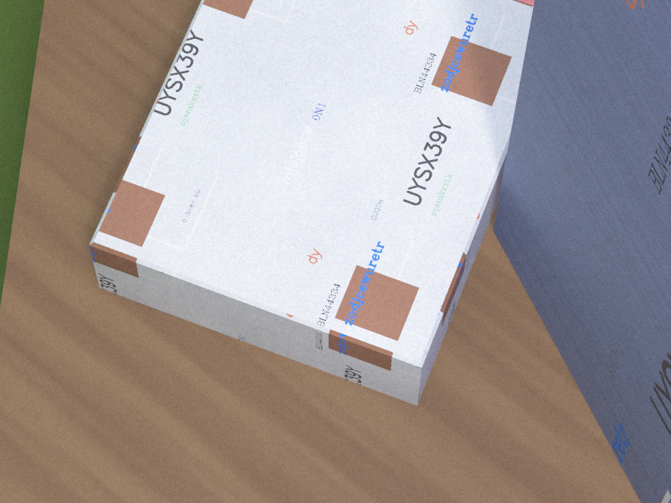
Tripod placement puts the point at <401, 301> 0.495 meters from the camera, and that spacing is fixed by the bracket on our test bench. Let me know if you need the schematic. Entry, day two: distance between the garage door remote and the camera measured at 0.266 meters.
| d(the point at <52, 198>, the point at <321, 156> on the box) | 0.067 meters |
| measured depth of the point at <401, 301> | 0.495 meters |
